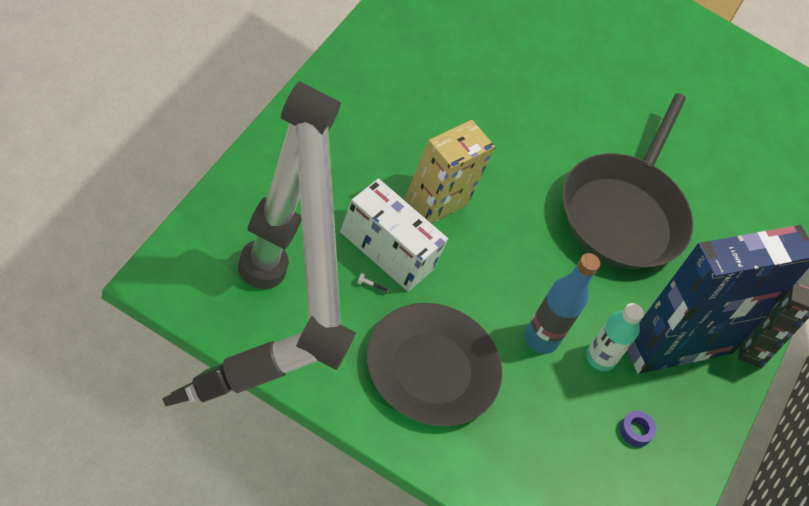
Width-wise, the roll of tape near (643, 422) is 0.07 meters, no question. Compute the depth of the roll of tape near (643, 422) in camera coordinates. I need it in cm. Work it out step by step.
True span ≈ 7.0 cm, as given
Edges: (624, 417), (650, 440)
Span in pixels = √((650 - 624)² + (440 - 417)²) = 35 px
Focal length ≈ 1370 px
Depth = focal length × true span / span in pixels = 1370 × 7.0 / 35 = 274.0 cm
